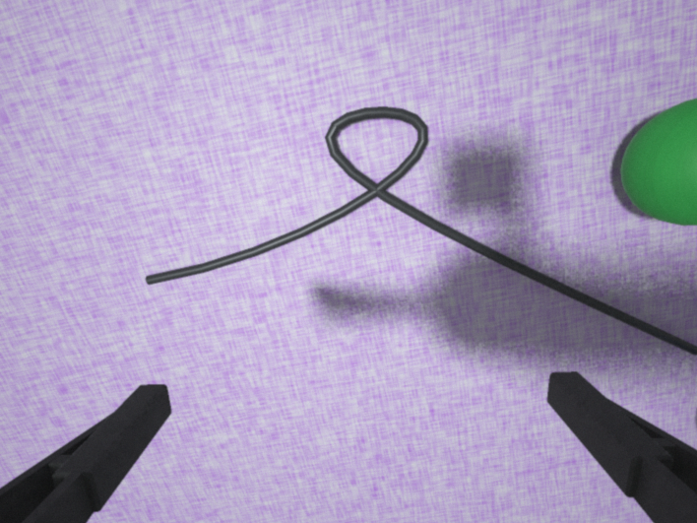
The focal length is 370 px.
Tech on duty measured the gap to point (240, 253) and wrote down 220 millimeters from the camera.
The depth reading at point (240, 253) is 220 millimeters.
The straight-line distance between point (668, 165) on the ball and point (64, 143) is 308 millimeters.
